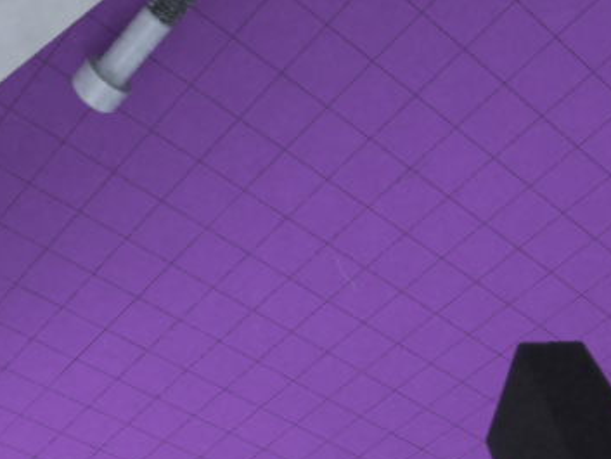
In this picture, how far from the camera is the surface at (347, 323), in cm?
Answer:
About 25.8 centimetres.
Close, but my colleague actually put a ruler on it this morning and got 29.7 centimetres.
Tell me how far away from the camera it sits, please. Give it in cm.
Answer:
29.7 centimetres.
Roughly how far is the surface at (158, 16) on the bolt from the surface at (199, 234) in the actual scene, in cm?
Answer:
About 8 centimetres.
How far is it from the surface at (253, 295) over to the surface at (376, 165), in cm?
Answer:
About 6.1 centimetres.
